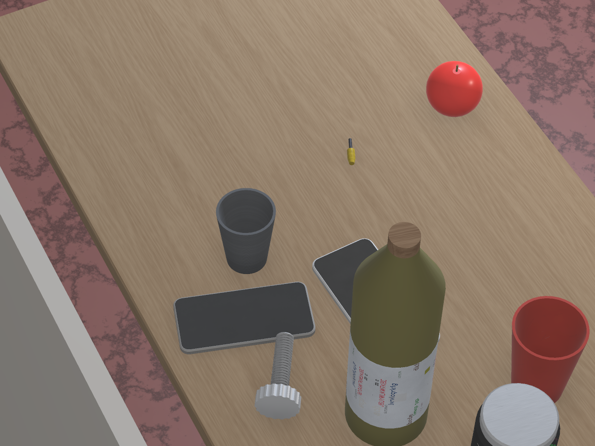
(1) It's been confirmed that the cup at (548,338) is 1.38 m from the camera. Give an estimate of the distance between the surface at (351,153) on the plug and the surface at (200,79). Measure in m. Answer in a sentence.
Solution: It comes to 0.17 m.
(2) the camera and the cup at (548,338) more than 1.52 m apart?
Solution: No.
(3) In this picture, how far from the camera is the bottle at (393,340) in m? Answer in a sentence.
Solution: That's 1.23 m.
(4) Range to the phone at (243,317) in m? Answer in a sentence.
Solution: That's 1.43 m.
